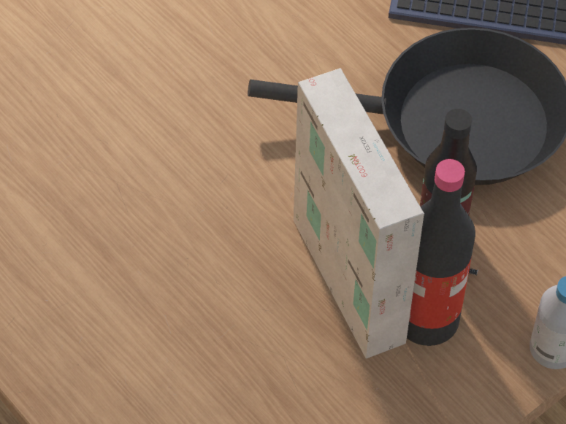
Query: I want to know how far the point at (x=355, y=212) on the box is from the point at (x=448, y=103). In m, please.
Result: 0.42
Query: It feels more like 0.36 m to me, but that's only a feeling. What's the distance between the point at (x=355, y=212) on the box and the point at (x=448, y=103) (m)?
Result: 0.42
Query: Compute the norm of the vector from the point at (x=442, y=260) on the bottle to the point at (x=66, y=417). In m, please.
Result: 0.46
